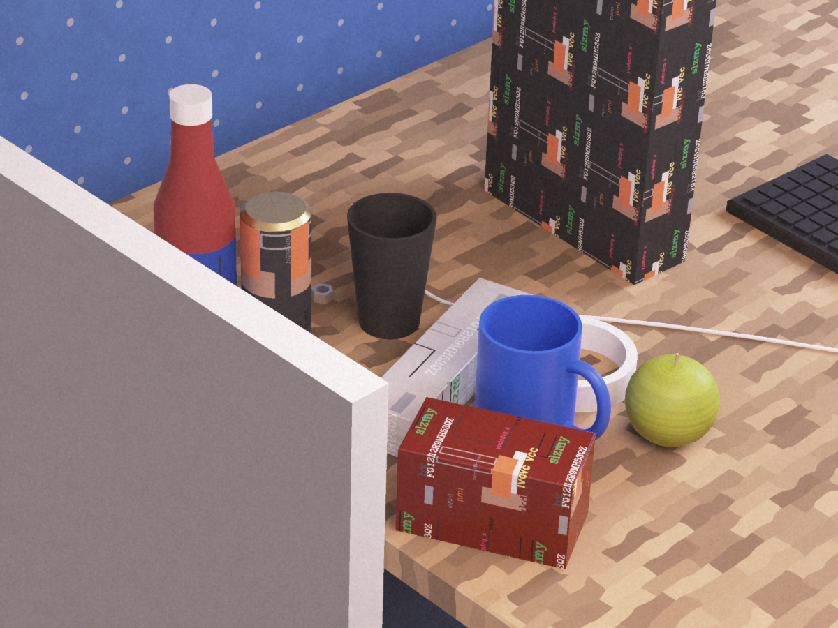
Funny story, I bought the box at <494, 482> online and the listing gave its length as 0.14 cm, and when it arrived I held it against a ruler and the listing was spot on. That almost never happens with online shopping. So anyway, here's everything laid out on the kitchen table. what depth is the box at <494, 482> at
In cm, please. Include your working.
0.14 cm can't be right, so I'll go by the picture.
Real size ≈ 13.7 cm
Edges: (397, 462), (588, 502)
Size in the image = √((588 − 397)² + (502 − 462)²) = 195 px
Focal length ≈ 2190 px
Depth = focal length × real size ÷ size in the image = 2190 × 13.7 ÷ 195 = 153.9 cm
